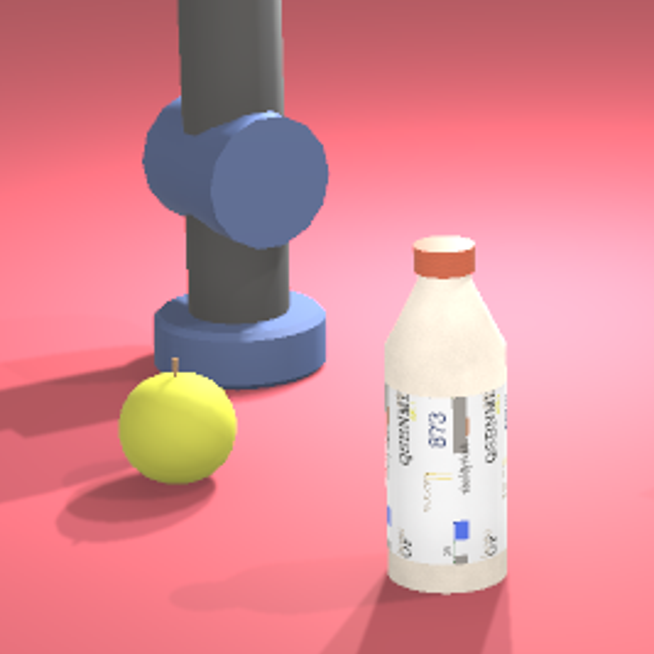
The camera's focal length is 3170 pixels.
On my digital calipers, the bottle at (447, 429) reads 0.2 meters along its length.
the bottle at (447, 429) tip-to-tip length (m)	0.2
